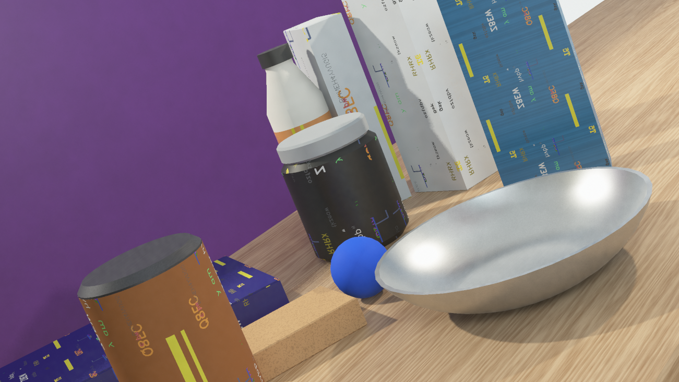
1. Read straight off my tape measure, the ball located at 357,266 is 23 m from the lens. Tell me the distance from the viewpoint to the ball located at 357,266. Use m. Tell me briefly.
About 0.646 m, going by the photo. Is 23 m a typo?
